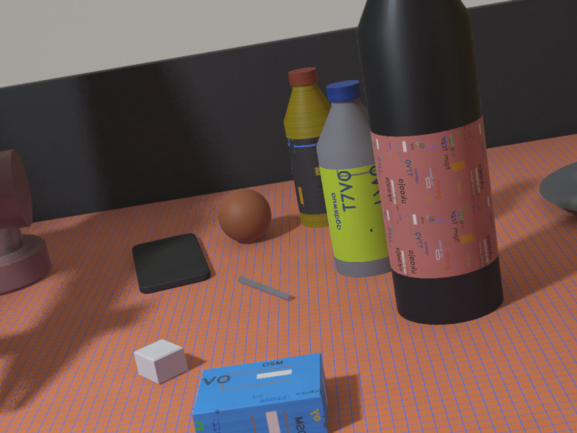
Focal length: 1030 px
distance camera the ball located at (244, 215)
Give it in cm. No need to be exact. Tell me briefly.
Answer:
About 107 cm from the camera.
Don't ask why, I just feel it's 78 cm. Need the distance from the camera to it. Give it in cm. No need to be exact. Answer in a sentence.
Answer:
The depth is 107 cm.
